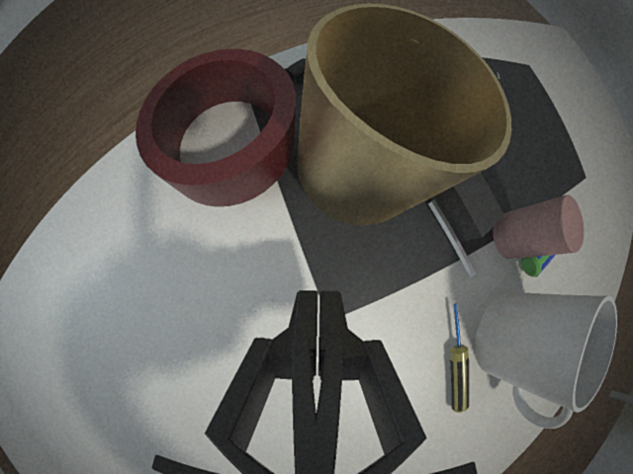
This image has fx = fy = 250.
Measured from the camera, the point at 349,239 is 6.7 inches away.
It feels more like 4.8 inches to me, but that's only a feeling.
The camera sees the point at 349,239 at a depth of 6.7 inches.
